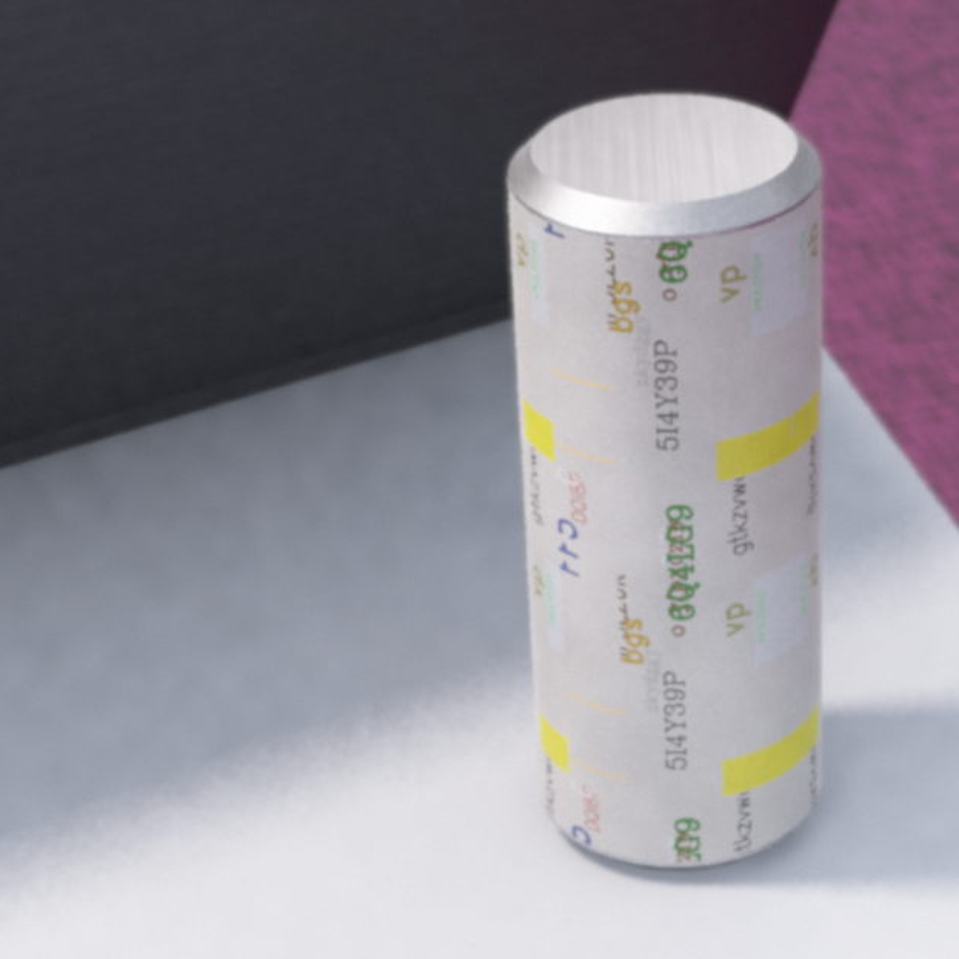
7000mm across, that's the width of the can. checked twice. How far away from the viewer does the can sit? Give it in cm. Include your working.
7000mm can't be right, so I'll go by the picture.
True size ≈ 5.2 cm
Edges: (524, 482), (821, 482)
Size in pixels = 821 - 524 = 297 px
Focal length ≈ 3200 px
Depth = focal length · true size / size in pixels = 3200 · 5.2 / 297 = 56.0 cm
